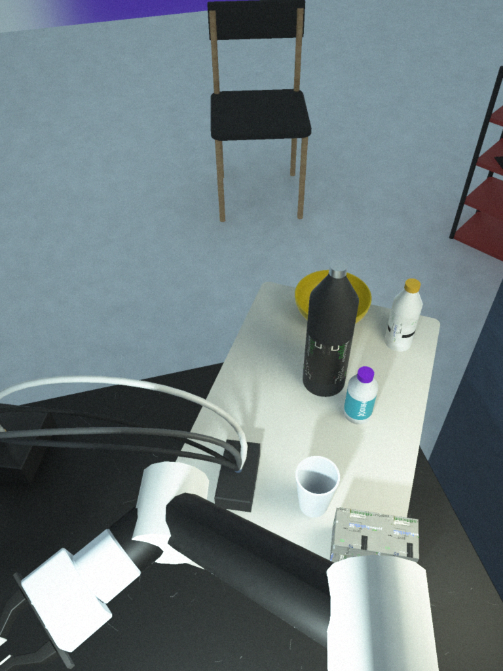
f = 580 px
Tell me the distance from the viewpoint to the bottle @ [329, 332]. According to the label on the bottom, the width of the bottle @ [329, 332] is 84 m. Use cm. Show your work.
84 m can't be right, so I'll go by the picture.
Real size ≈ 8.4 cm
Opposite edges: (307, 324), (353, 332)
Size in pixels = sqrt((353 - 307)^2 + (332 - 324)^2) = 47 px
Distance = focal length * real size / size in pixels = 580 * 8.4 / 47 = 103.7 cm
